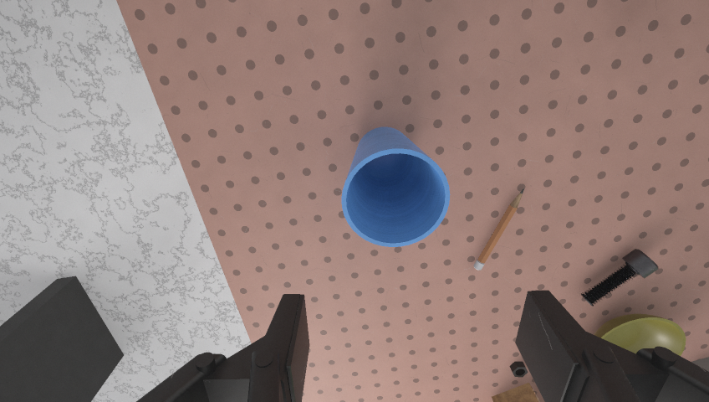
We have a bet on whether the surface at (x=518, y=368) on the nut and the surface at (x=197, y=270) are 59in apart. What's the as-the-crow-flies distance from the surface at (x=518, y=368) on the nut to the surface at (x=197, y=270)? approx. 51.1in
